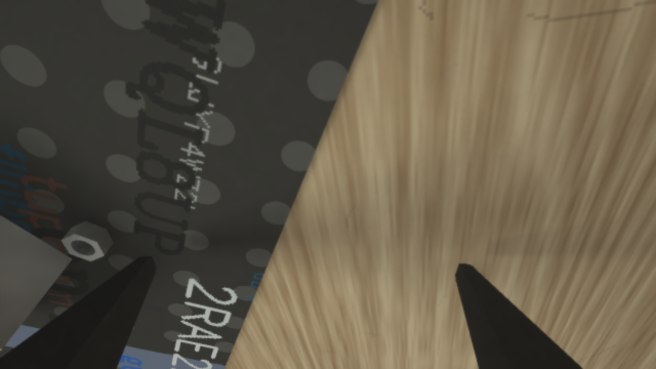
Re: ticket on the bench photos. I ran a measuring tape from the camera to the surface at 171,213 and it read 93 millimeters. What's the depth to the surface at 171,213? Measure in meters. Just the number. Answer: 0.093
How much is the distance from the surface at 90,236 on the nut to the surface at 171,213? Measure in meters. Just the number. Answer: 0.023
